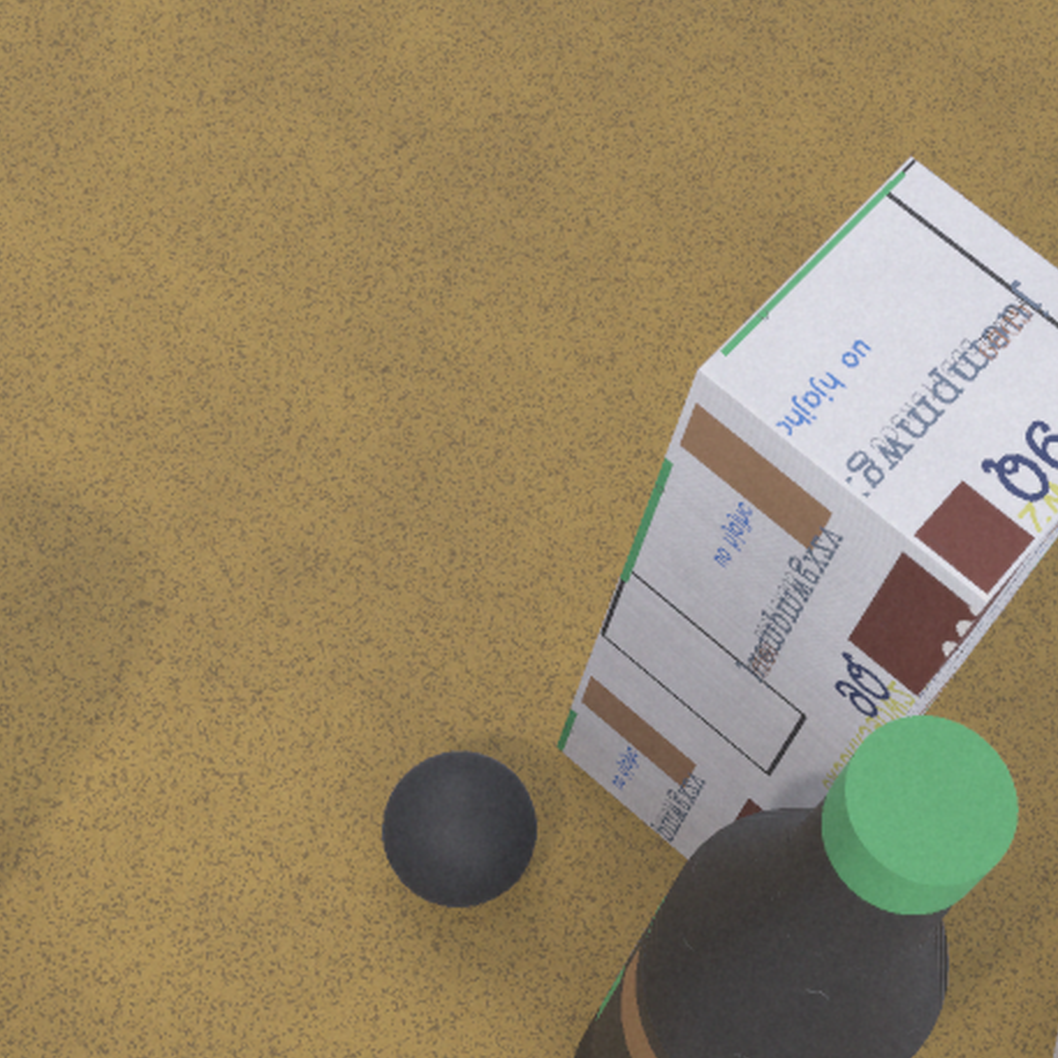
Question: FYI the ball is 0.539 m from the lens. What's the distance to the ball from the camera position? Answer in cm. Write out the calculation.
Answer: Distance from the camera = 53.9 cm (as stated)
No estimate is needed, so the answer is 53.9 cm.
